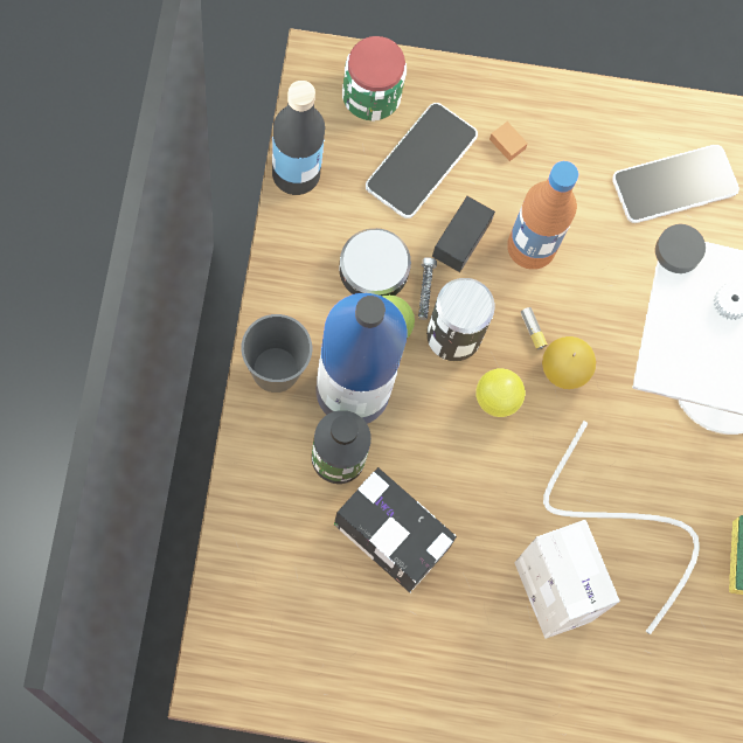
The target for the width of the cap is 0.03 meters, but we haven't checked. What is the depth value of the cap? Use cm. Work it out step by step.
Physical span ≈ 5.4 cm
Edges: (655, 248), (705, 248)
Apparent span = 705 − 655 = 50 px
Focal length ≈ 1720 px
Depth = focal length × physical span ÷ apparent span = 1720 × 5.4 ÷ 50 = 185.8 cm
